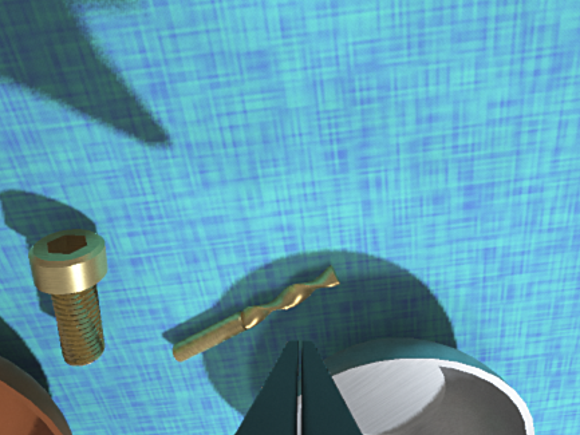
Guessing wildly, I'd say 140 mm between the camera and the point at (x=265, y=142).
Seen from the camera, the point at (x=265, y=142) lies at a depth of 154 mm.
